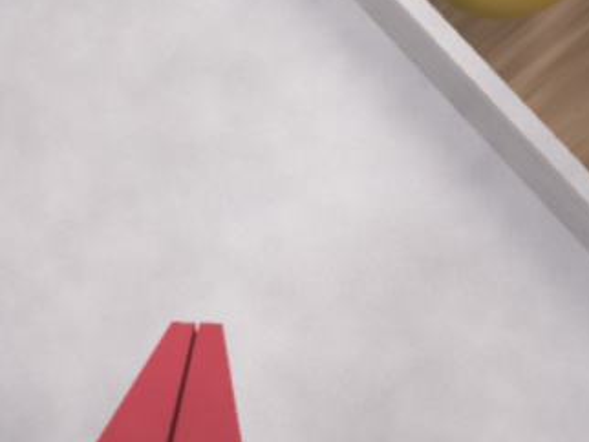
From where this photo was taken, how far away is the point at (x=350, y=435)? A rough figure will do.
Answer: 5 inches
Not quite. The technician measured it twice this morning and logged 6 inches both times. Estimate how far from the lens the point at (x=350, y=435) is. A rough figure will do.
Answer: 6 inches
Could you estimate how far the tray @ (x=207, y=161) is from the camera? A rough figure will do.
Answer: 6 inches
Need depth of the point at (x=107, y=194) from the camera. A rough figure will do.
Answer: 6 inches
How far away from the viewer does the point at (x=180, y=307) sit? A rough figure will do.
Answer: 6 inches
